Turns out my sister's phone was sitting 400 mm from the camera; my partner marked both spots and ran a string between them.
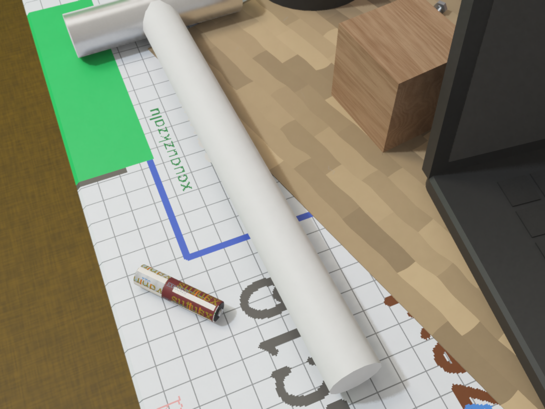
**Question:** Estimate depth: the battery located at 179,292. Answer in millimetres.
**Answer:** 280 mm

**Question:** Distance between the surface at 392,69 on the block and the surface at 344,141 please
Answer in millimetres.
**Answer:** 56 mm

